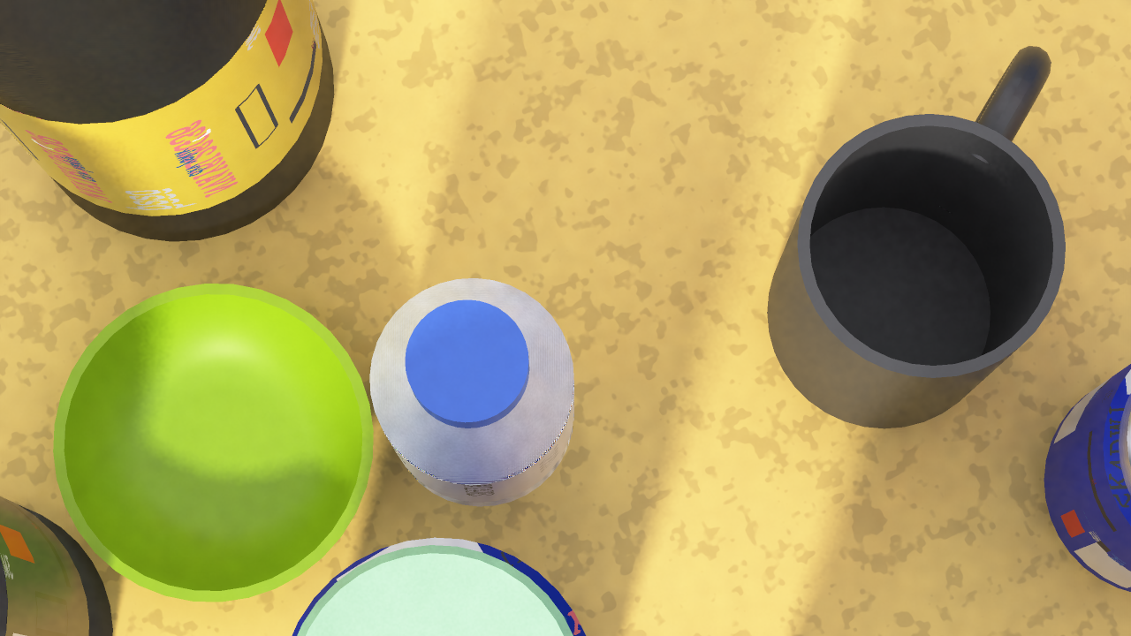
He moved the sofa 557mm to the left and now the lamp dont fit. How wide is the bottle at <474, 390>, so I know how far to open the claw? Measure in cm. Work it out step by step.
Depth ≈ 72.7 cm
Endpoints: (370, 392), (573, 392)
Apparent size = 573 - 370 = 203 px
Focal length ≈ 2880 px
True size = depth * apparent size / focal length = 72.7 * 203 / 2880 = 5.1 cm
